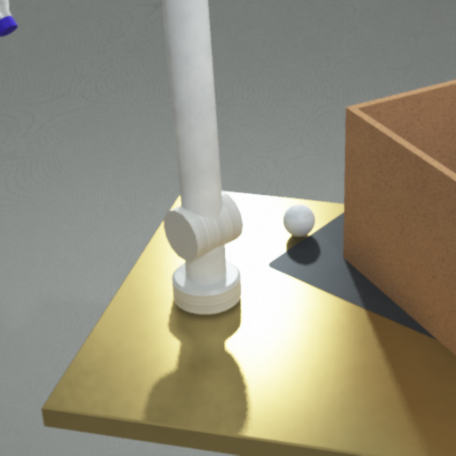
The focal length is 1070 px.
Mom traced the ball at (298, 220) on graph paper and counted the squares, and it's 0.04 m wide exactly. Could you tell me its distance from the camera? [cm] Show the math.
Actual size = 4.0 cm (from the question)
Endpoints: (283, 215), (314, 225)
Size in the image = sqrt((314 - 283)**2 + (225 - 215)**2) = 33 px
Depth = focal length * actual size / size in the image = 1070 * 4.0 / 33 = 129.7 cm
